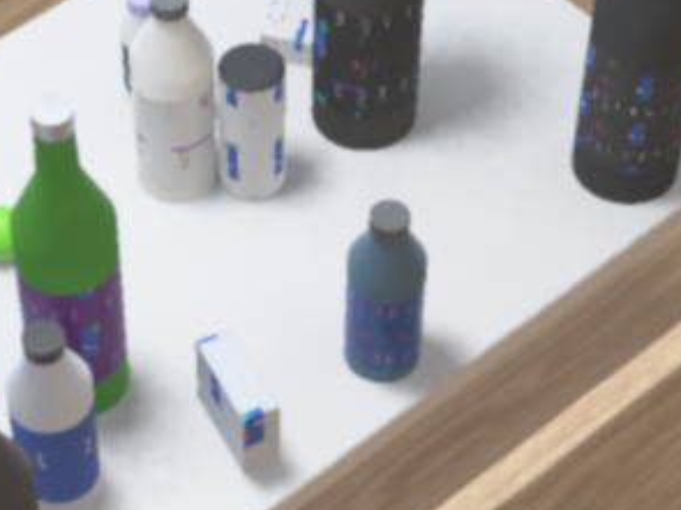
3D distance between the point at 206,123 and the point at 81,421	0.3 meters
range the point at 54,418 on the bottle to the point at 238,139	0.3 meters
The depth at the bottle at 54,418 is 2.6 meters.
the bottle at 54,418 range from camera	2.6 meters
